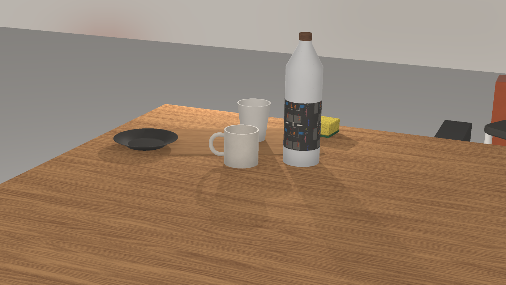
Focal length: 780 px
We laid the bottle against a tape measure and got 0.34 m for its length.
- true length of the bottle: 0.34 m
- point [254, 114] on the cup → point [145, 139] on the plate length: 0.31 m
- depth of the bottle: 1.95 m
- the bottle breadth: 0.09 m
